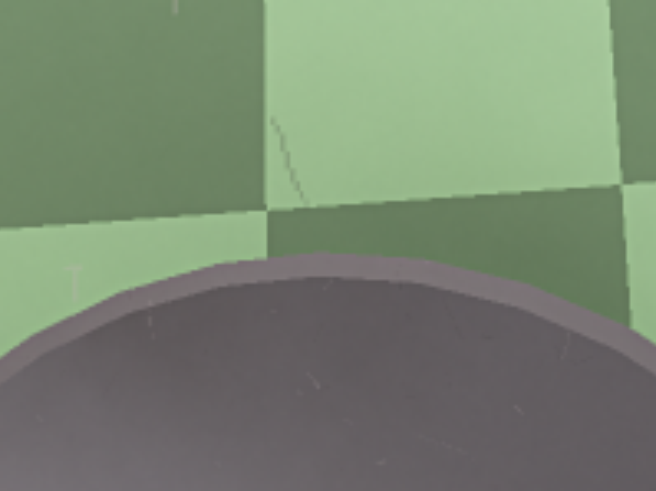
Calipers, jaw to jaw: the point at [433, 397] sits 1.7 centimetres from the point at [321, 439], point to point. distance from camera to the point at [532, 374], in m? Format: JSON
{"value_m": 0.138}
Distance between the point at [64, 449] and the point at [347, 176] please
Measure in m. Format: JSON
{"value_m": 0.057}
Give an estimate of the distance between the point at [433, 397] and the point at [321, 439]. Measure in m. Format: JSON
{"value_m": 0.017}
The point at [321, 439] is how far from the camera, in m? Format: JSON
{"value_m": 0.151}
